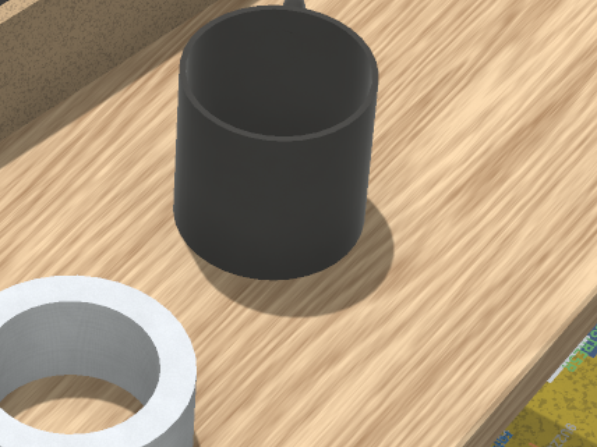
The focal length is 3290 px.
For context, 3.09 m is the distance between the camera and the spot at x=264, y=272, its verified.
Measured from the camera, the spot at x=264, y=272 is 3.09 m away.
